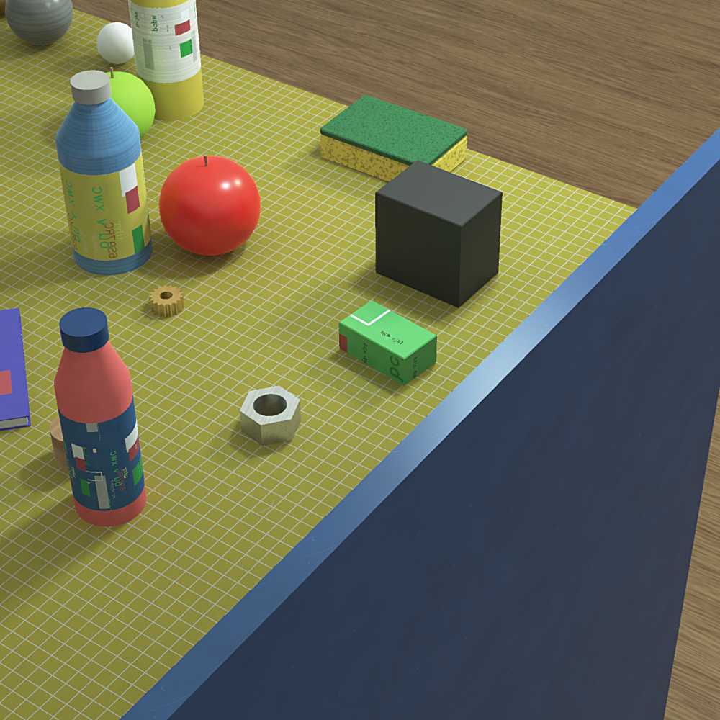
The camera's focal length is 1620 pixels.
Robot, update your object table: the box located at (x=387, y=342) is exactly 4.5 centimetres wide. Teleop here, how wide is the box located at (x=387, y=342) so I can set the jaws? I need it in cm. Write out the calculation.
Actual size = 4.5 cm (as stated)
So the width is 4.5 cm.
